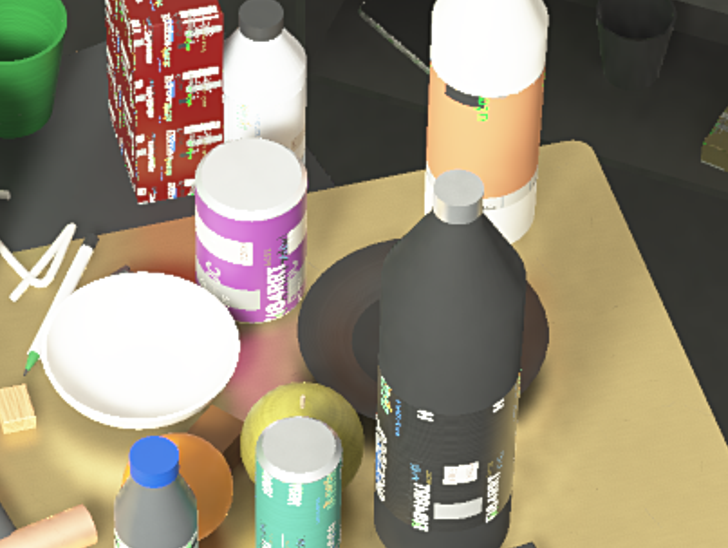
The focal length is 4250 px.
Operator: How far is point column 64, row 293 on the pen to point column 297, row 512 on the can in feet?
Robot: 1
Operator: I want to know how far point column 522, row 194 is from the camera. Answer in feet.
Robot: 9
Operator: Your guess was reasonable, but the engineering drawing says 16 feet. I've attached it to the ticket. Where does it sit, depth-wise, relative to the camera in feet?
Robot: 16
